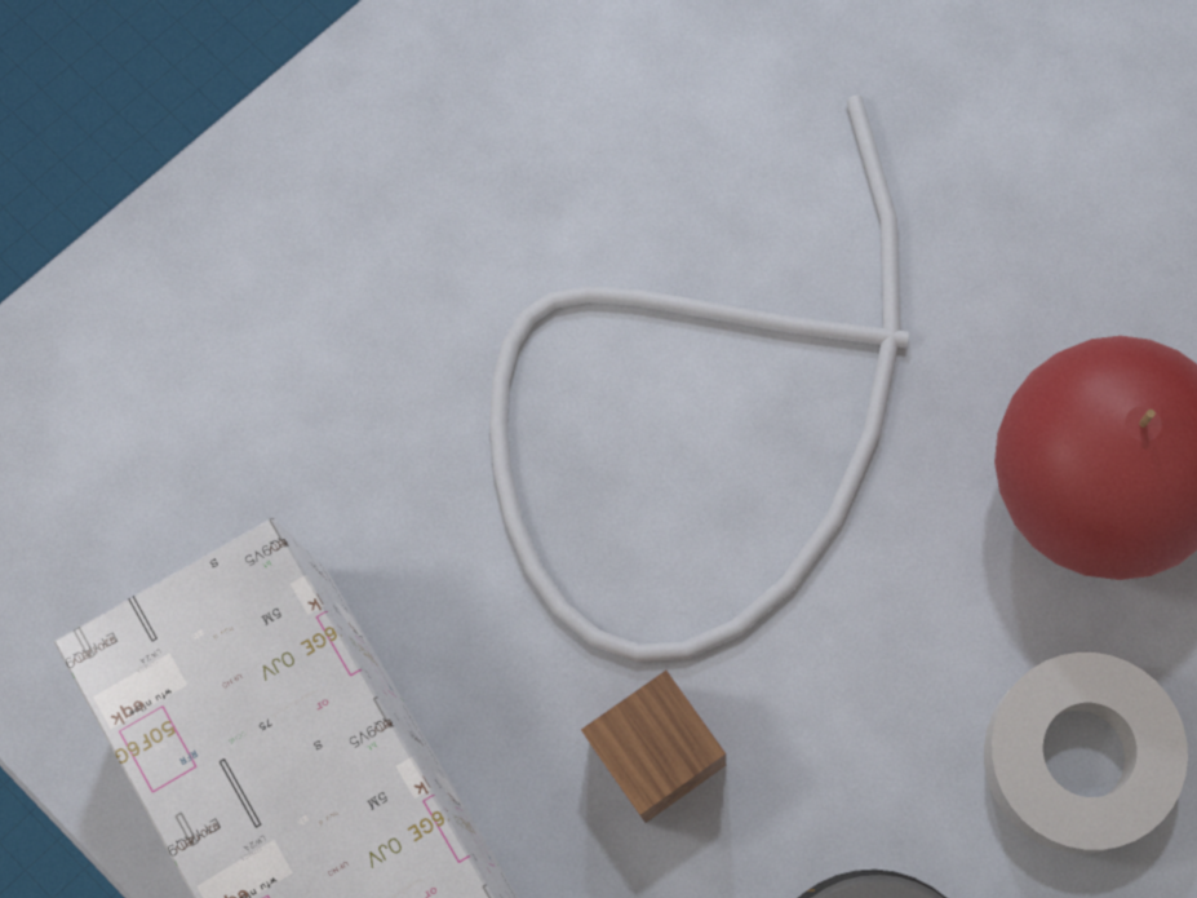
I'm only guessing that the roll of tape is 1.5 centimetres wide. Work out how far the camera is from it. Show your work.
True size: about 6.9 cm
Edge pixels: (984, 752), (1187, 752)
Size in the image = 1187 - 984 = 203 px
Focal length: about 1690 px
Depth = focal length * true size / size in the image = 1690 * 6.9 / 203 = 57.4 cm
